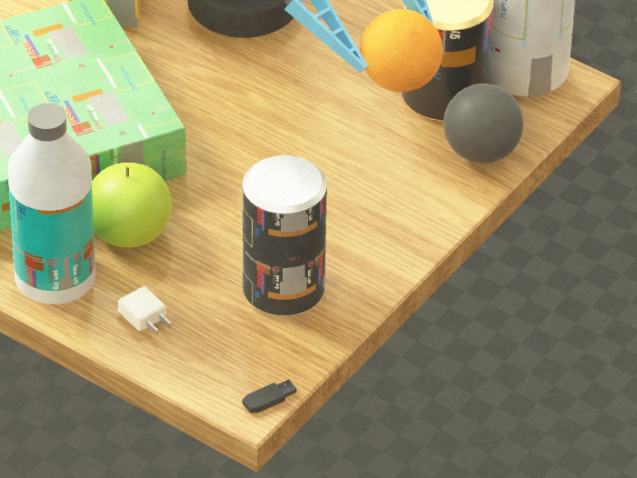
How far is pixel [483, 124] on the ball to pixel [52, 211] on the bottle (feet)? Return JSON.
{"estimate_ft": 1.3}
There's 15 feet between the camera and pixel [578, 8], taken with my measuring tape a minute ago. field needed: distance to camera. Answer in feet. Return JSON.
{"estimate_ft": 15}
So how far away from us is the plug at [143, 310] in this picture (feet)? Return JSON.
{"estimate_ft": 9.6}
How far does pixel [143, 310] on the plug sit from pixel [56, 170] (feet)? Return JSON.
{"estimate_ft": 0.5}
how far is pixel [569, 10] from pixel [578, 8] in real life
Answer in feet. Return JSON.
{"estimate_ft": 4.9}
